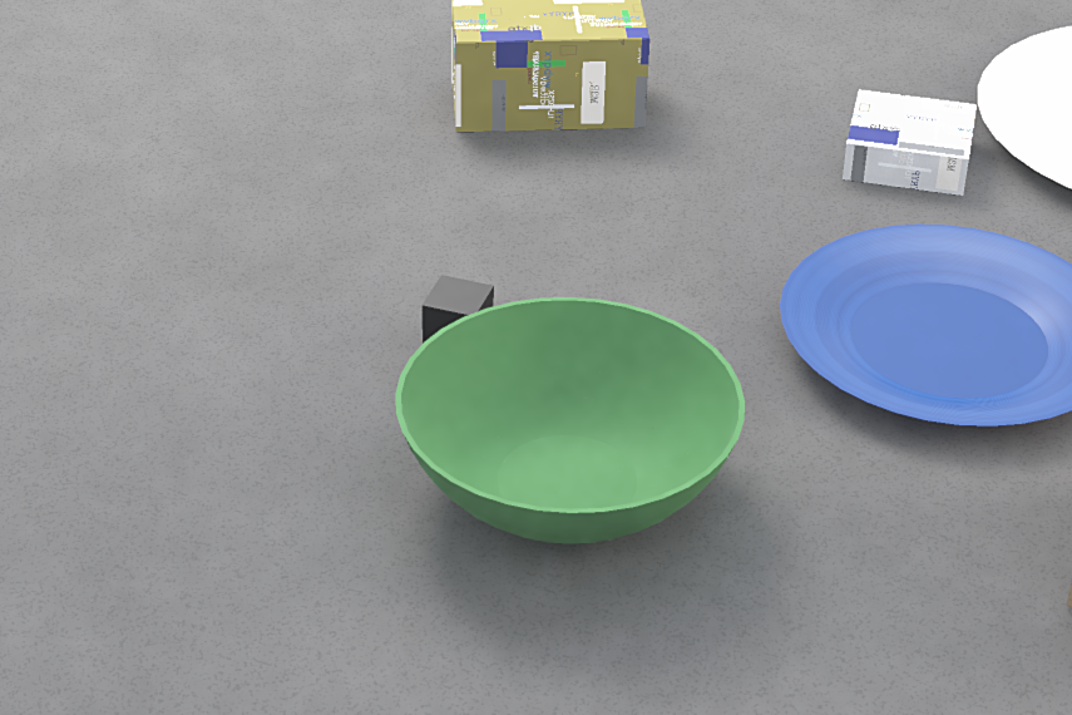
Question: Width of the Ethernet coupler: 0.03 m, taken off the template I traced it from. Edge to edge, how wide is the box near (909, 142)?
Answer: Width-wise, the box near (909, 142) comes in at 0.08 m.

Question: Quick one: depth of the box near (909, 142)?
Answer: The distance between the lens and the box near (909, 142) is 1.41 m.

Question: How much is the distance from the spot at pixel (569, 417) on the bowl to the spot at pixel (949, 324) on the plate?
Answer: Going straight from the spot at pixel (569, 417) on the bowl to the spot at pixel (949, 324) on the plate covers 0.25 m.

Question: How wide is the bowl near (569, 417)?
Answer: The true width of the bowl near (569, 417) is 0.18 m.

